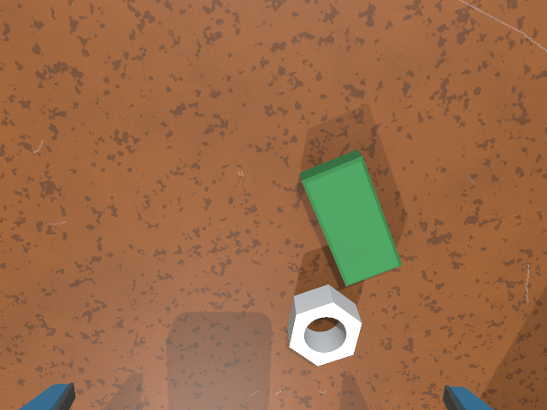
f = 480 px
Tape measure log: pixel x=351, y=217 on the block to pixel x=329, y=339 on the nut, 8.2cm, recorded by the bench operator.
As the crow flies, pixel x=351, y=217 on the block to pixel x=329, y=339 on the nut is 8.2cm.
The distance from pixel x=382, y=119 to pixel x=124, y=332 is 19.4cm.
